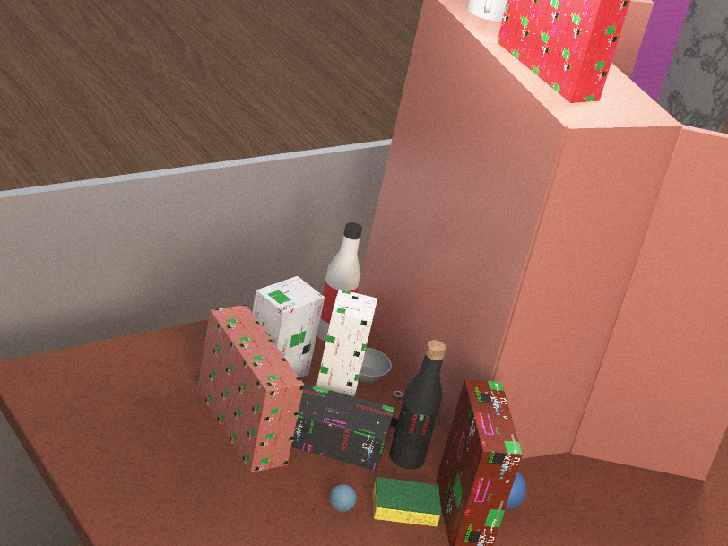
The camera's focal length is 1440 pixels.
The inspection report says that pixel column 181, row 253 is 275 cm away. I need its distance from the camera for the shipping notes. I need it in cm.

275

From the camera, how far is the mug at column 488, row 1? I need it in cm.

230

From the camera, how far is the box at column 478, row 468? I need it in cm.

212

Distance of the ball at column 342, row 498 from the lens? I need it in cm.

222

